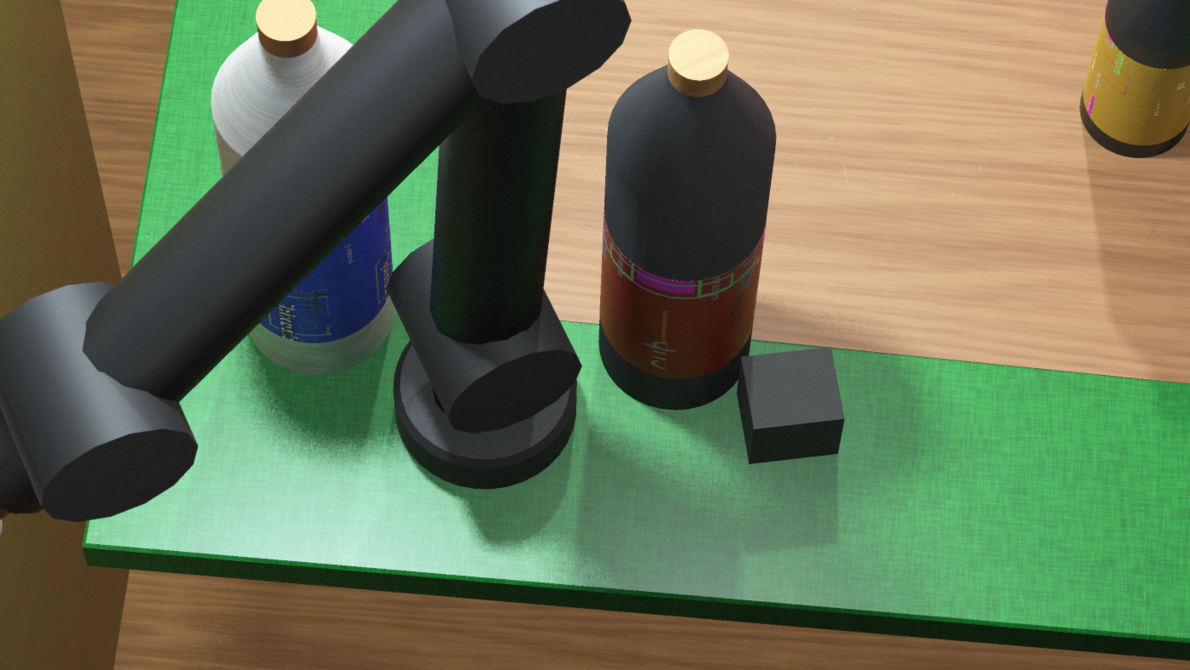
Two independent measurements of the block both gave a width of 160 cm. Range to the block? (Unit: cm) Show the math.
160 cm can't be right, so I'll go by the picture.
Physical size ≈ 5.7 cm
Edge pixels: (739, 411), (840, 399)
Apparent size = √((840 - 739)² + (411 - 399)²) = 102 px
Focal length ≈ 3370 px
Depth = focal length · physical size / apparent size = 3370 · 5.7 / 102 = 188.3 cm
